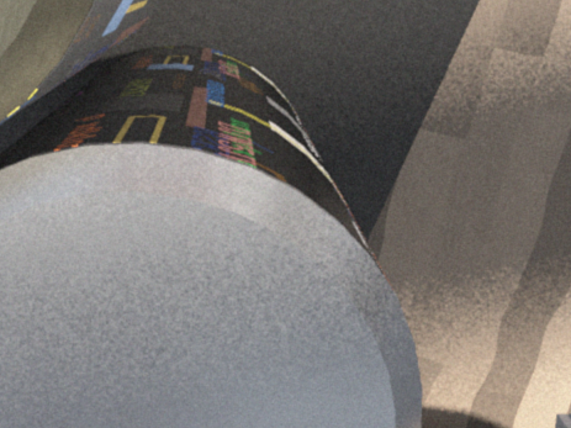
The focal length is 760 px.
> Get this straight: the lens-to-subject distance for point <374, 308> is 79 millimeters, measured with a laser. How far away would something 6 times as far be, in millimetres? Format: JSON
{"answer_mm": 474}
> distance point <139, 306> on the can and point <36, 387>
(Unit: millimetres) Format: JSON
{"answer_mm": 14}
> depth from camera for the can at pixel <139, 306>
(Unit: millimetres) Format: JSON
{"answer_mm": 75}
